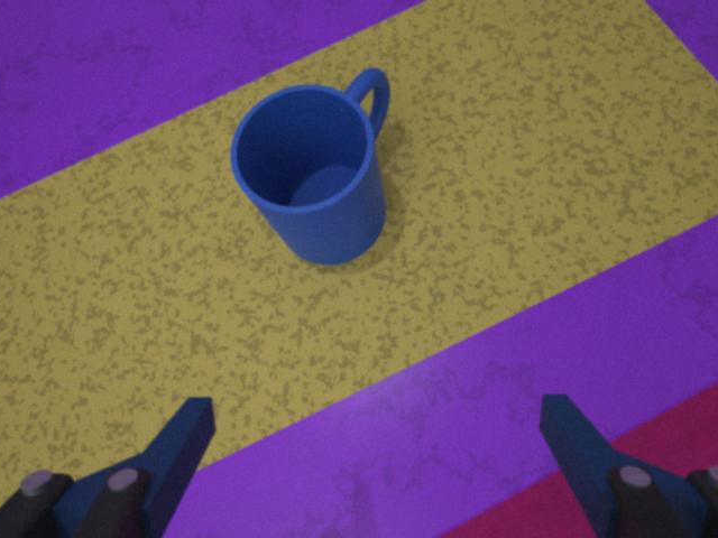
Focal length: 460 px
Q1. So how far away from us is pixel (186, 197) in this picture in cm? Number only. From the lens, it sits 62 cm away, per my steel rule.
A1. 62

